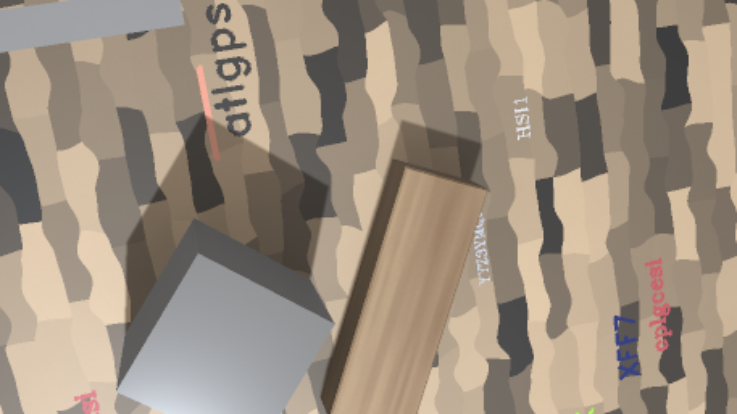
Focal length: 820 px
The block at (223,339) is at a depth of 8.3 inches.
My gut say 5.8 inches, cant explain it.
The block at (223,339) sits 8.3 inches from the camera.
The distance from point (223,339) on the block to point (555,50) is 5.3 inches.
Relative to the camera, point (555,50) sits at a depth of 10.1 inches.
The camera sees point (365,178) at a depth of 9.9 inches.
